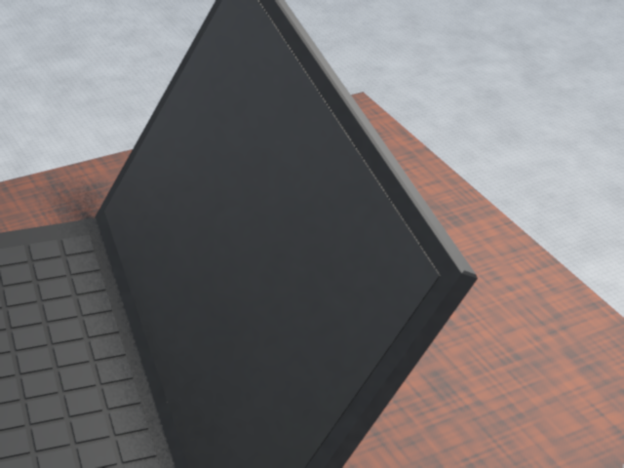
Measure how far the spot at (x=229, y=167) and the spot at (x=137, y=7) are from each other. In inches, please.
approx. 72.5 inches
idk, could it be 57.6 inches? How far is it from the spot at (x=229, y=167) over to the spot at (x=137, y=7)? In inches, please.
approx. 72.5 inches
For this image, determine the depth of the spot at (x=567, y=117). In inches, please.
approx. 82.9 inches
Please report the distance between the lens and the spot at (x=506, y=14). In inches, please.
approx. 95.4 inches
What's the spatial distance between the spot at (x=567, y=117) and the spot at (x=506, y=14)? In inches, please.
approx. 15.6 inches
